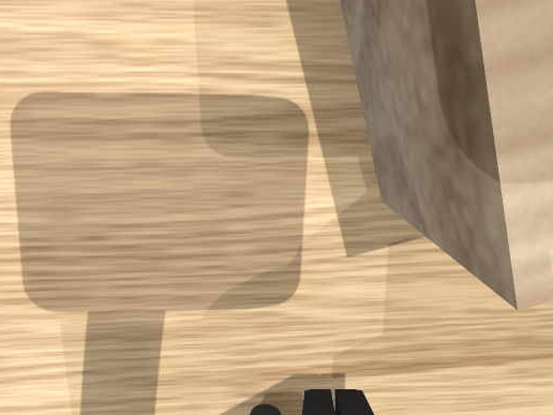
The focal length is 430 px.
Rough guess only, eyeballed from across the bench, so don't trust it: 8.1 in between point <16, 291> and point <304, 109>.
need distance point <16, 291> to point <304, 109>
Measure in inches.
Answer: around 2.8 in
